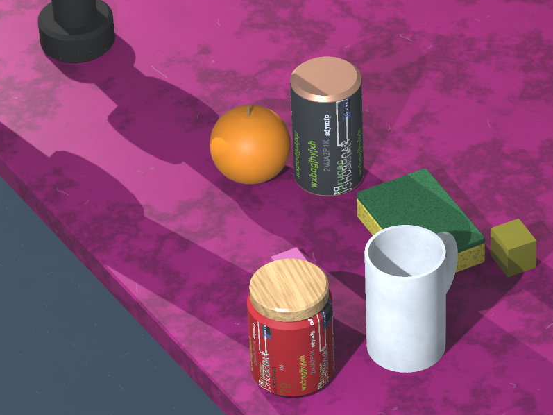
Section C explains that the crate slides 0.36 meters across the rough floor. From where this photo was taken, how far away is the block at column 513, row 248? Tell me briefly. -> The distance between the lens and the block at column 513, row 248 is 2.66 meters.
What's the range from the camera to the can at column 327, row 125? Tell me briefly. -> Measured from the camera, the can at column 327, row 125 is 2.71 meters away.
